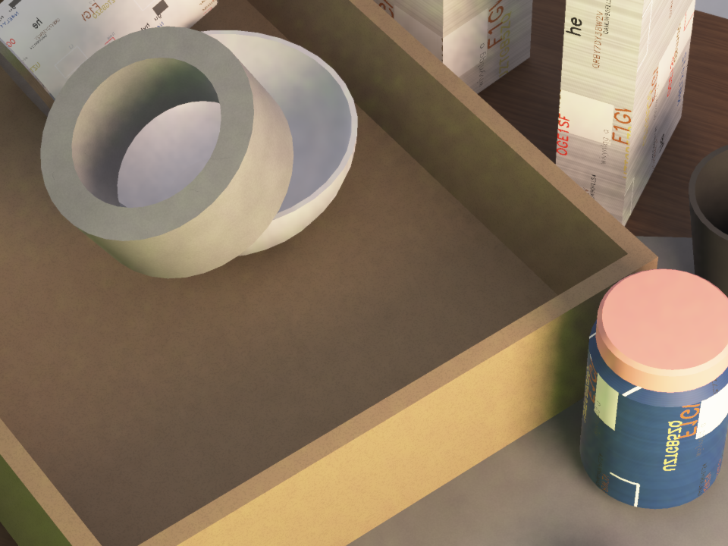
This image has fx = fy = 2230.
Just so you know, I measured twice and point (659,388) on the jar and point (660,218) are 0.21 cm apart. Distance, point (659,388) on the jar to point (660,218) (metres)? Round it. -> About 0.21 m, going by the photo. Is 0.21 cm a typo?
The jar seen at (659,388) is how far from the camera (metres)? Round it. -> 0.96 m
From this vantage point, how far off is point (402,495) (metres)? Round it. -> 1.02 m
